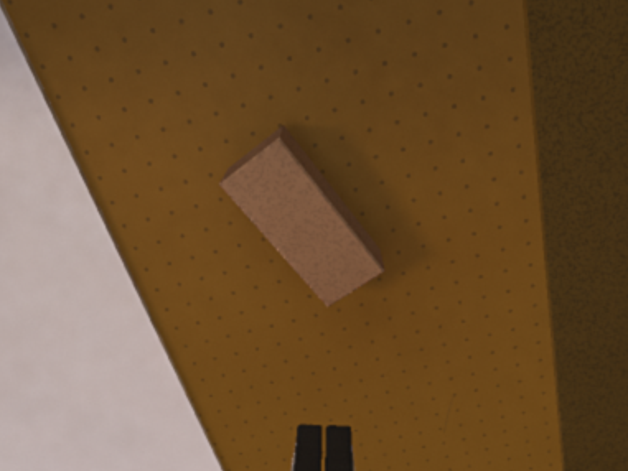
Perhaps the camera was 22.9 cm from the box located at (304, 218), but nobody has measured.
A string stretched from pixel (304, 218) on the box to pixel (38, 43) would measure 10.7 cm.
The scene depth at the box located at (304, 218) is 17.6 cm.
